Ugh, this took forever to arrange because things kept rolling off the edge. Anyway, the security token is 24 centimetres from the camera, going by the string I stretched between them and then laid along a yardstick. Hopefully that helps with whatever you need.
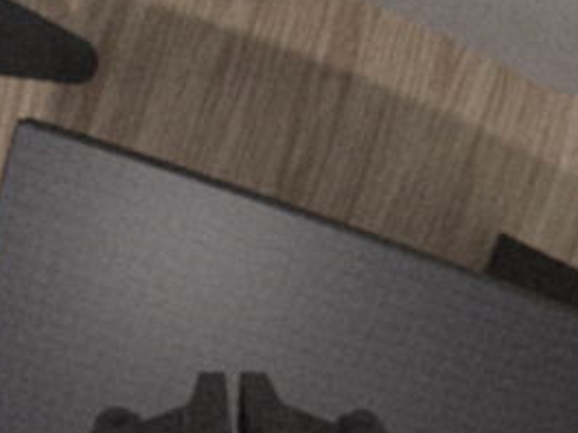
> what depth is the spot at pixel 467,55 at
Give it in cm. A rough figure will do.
111 centimetres.
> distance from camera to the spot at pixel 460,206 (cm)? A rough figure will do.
117 centimetres.
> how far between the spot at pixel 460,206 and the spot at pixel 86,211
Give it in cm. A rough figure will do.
100 centimetres.
